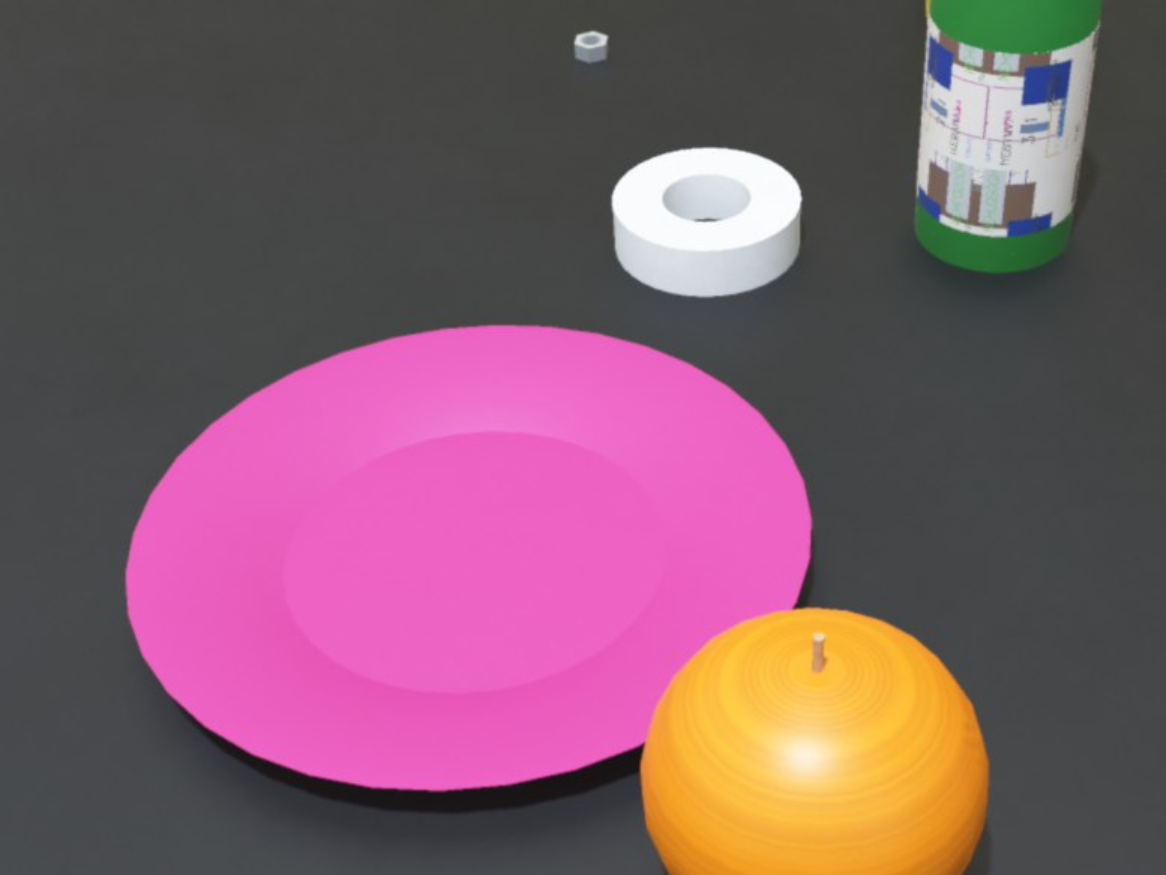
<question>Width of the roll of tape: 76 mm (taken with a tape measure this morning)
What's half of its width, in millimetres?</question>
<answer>38 mm</answer>
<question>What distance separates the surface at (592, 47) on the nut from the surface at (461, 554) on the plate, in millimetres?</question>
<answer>Approximately 359 mm</answer>
